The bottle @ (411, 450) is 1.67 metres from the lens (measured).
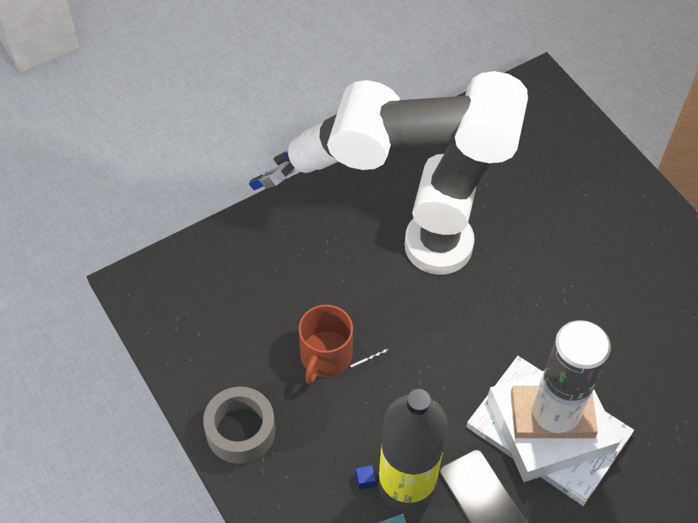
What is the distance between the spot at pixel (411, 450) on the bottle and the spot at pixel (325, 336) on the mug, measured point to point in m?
0.43 metres.
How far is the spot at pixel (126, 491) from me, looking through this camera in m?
2.71 metres.
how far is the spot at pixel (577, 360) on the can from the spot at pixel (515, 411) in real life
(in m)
0.25 metres.
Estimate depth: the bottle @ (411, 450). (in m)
1.67 metres.
